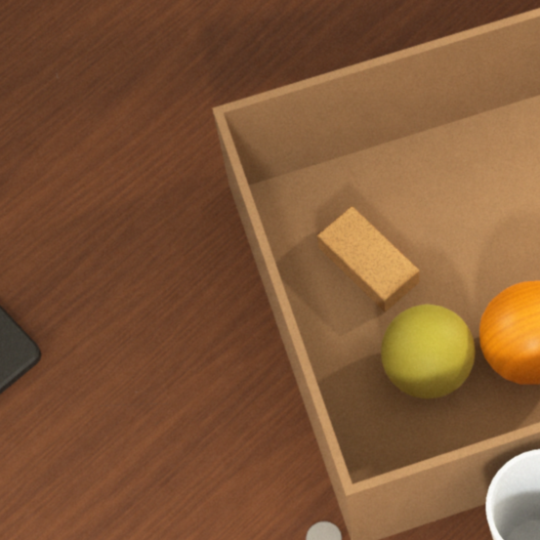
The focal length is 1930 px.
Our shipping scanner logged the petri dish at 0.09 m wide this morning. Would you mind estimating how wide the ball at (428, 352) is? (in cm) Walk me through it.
Distance from the camera ≈ 134.6 cm
Opposite edges: (381, 351), (474, 351)
Span in the image = 474 - 381 = 93 px
Real span = distance from the camera × span in the image / focal length = 134.6 × 93 / 1930 = 6.5 cm
